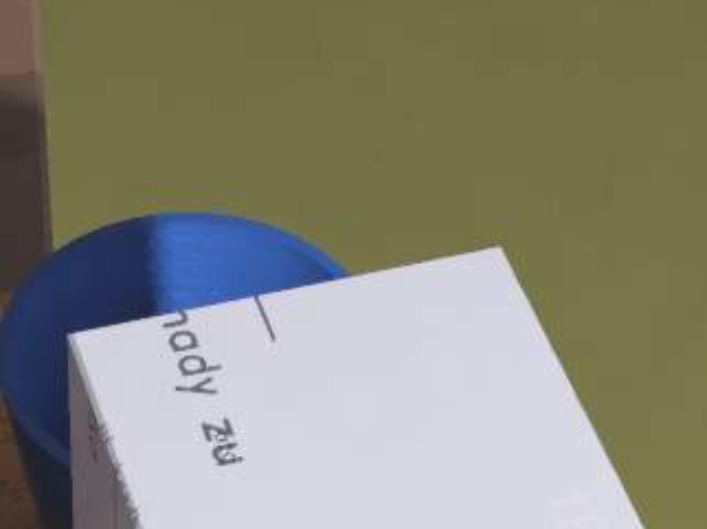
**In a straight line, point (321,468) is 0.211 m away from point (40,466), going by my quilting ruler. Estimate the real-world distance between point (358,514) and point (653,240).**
About 1.737 m.

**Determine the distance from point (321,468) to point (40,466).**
0.211 m.

